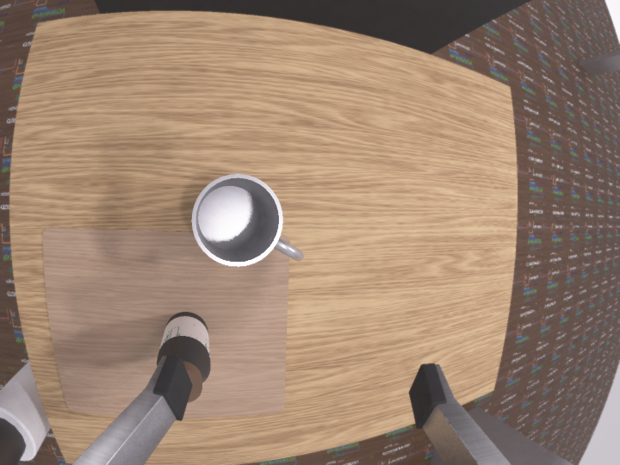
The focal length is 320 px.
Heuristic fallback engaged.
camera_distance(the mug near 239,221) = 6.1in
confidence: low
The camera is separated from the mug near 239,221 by 12.4in.
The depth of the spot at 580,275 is 66.6in.
